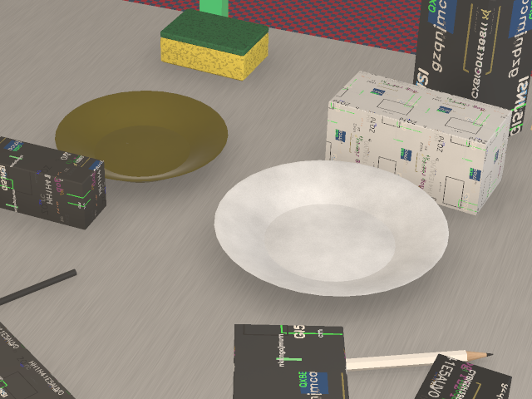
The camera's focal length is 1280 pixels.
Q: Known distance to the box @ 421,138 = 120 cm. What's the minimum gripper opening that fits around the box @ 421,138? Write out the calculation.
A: Depth ≈ 120.0 cm (as stated)
Edge pixels: (405, 178), (428, 89)
Size in pixels = √((428 - 405)² + (178 - 89)²) = 92 px
Physical size = depth · size in pixels / focal length = 120.0 · 92 / 1280 = 8.6 cm
